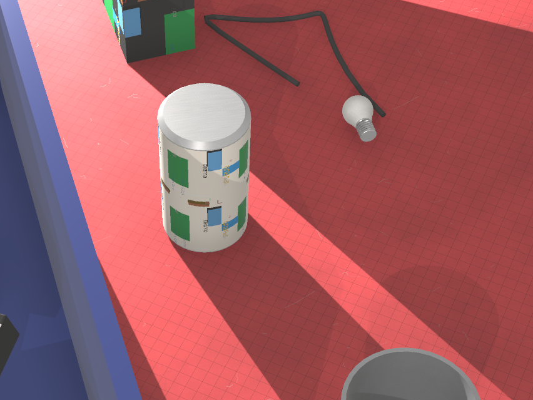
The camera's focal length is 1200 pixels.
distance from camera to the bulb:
97.9 centimetres.
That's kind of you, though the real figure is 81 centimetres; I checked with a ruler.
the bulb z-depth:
81 centimetres.
